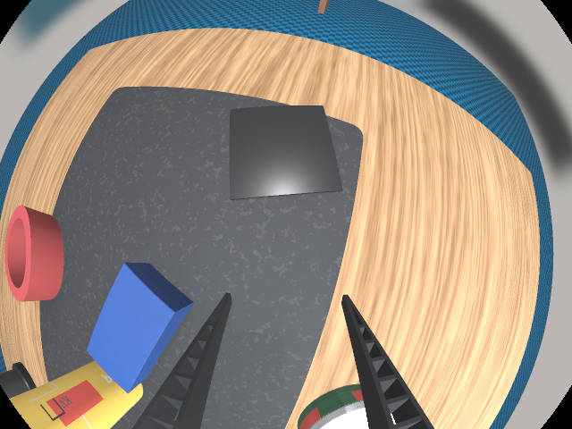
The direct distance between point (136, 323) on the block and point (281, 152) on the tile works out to 6.7 inches.
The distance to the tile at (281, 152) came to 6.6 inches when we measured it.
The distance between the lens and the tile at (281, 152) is 6.6 inches.
